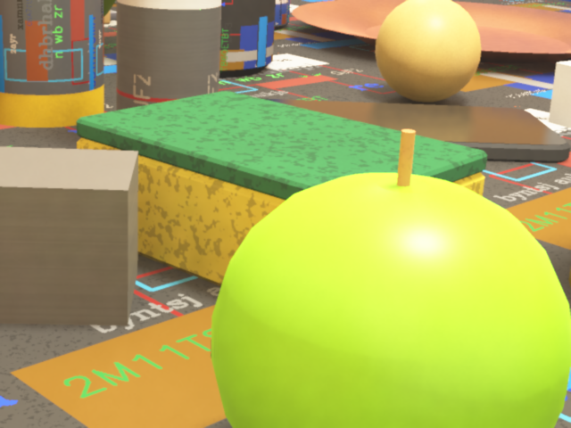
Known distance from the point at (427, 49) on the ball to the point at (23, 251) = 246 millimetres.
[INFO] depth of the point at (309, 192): 150 millimetres.
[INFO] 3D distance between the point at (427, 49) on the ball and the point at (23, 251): 246 millimetres.
